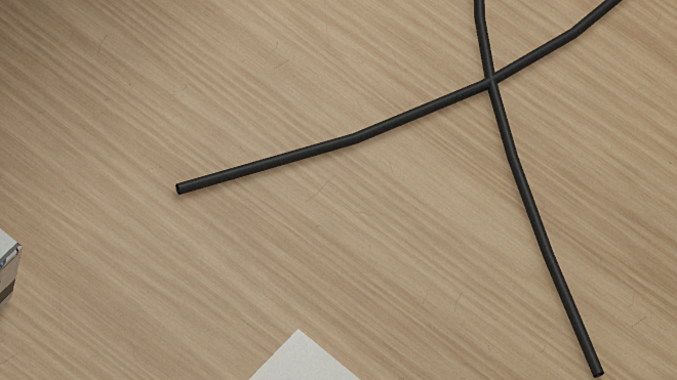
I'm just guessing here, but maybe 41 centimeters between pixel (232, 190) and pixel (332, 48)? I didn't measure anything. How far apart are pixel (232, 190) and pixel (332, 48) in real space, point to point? Taking depth into account, pixel (232, 190) and pixel (332, 48) are 7.7 centimeters apart.
